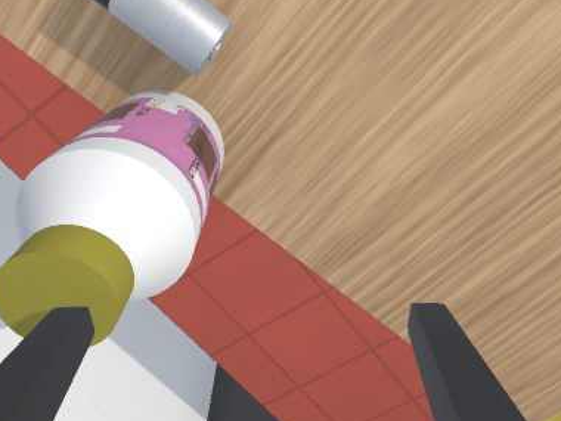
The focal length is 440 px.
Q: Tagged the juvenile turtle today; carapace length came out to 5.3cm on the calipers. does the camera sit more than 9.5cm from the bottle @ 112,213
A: yes
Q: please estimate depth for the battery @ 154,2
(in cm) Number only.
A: 16
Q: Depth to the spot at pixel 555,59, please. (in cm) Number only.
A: 19.2
